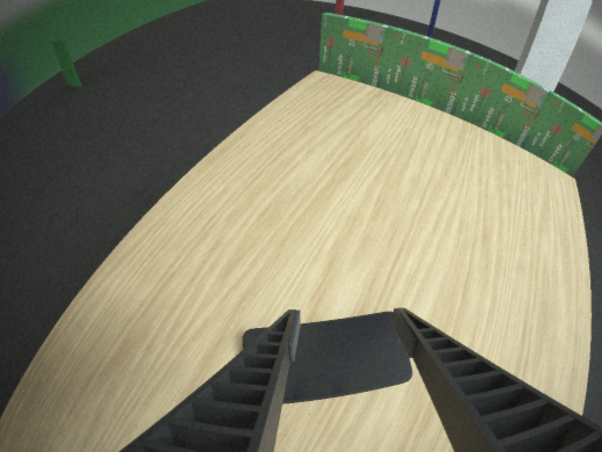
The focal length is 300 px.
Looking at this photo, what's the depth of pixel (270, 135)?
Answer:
Approximately 41.9cm
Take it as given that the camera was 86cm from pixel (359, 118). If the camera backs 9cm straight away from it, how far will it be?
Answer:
95cm
